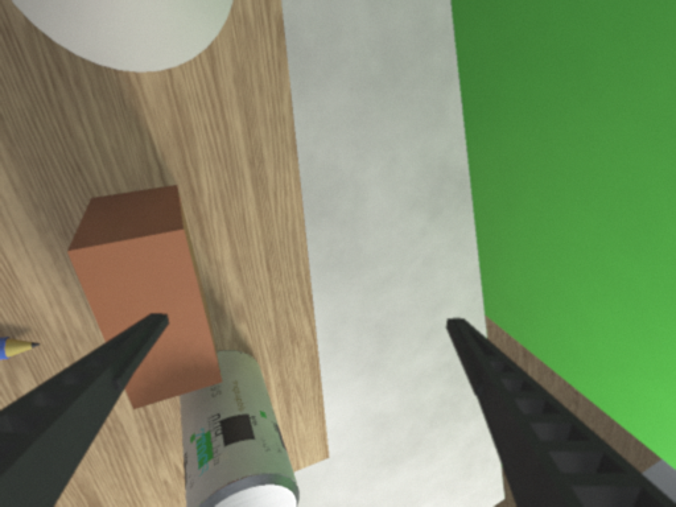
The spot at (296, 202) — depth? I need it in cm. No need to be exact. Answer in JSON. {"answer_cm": 29}
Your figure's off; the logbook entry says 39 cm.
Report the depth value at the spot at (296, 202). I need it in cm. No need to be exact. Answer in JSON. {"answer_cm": 39}
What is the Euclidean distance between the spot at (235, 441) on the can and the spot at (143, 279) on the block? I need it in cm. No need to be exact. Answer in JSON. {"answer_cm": 16}
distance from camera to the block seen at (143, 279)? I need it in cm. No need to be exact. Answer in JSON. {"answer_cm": 26}
